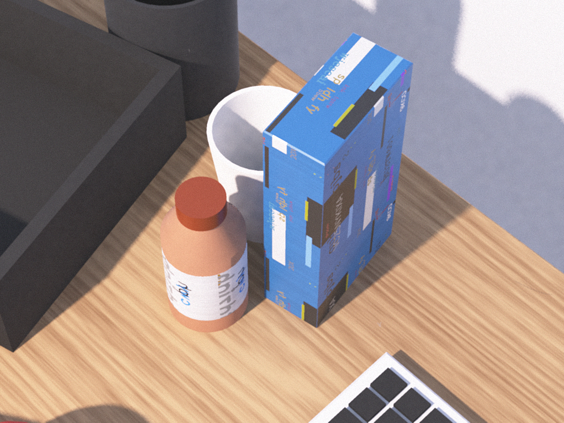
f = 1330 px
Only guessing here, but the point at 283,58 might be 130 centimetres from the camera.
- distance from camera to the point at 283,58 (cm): 147
